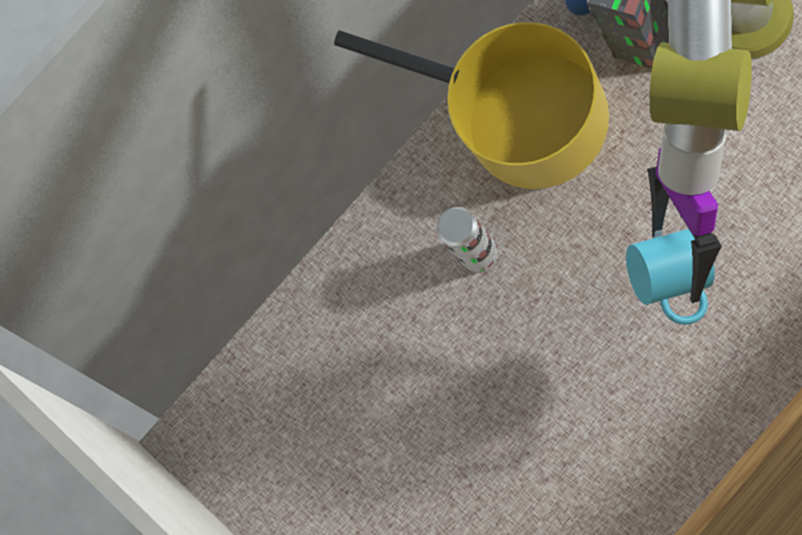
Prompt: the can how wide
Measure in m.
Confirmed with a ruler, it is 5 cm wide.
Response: 0.05

